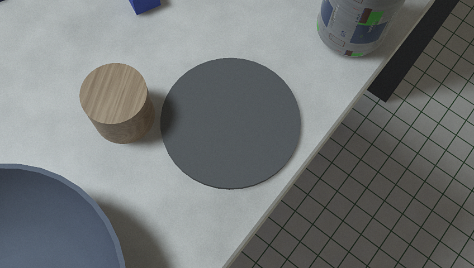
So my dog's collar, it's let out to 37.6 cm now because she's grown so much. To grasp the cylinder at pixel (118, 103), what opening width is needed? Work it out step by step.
Depth ≈ 32.7 cm
Edges: (89, 118), (147, 88)
Apparent size = √((147 − 89)² + (118 − 88)²) = 65 px
Focal length ≈ 510 px
True size = depth × apparent size ÷ focal length = 32.7 × 65 ÷ 510 = 4.2 cm
